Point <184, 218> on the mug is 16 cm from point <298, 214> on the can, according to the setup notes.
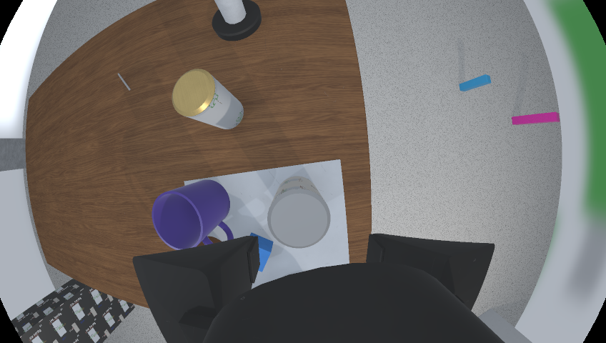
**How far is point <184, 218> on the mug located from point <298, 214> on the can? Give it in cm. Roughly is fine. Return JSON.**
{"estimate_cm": 16}

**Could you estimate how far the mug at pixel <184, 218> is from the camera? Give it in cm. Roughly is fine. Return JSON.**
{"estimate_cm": 22}

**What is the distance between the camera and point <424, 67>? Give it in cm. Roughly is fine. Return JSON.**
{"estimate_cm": 91}

